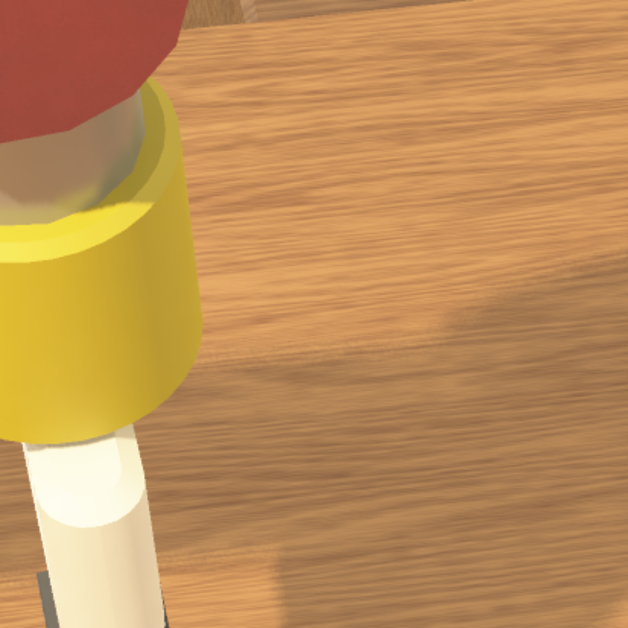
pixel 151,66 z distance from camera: 81cm
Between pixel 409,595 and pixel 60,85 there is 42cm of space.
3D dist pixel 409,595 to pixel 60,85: 42cm
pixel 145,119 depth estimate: 94cm
